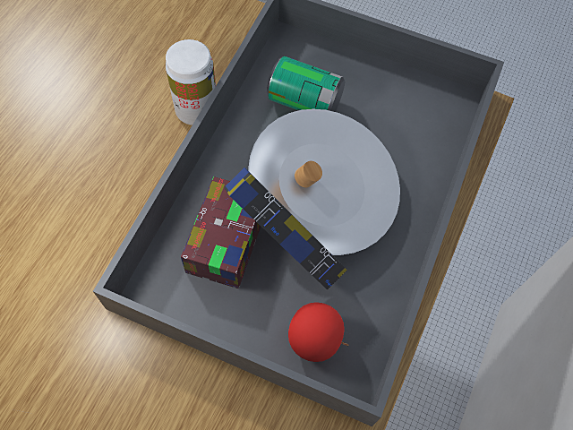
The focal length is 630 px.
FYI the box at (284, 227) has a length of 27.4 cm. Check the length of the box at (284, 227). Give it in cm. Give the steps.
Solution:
Physical size = 27.4 cm (given)
There's nothing to calculate: the length is 27.4 cm.
